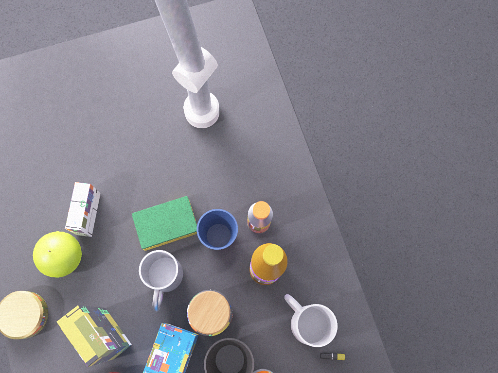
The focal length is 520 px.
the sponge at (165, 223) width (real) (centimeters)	7.6
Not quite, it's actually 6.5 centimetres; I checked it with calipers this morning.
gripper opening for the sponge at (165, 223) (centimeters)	6.5
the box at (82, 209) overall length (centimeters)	8.1
